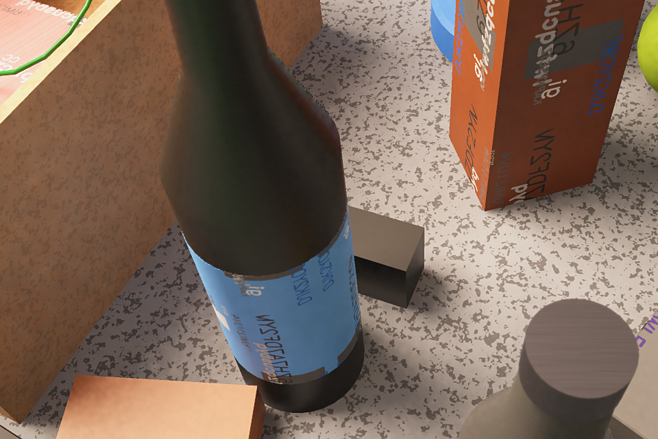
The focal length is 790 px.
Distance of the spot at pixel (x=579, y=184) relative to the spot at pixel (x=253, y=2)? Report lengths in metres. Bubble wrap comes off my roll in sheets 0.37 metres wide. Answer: 0.33 metres.
